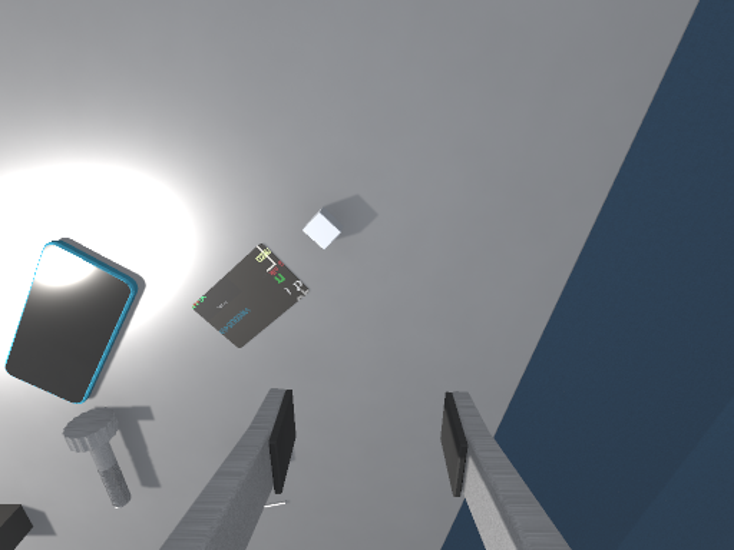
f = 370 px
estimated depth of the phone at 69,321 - 11.8 inches.
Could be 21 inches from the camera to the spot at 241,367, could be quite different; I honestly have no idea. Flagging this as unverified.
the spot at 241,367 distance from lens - 12.8 inches.
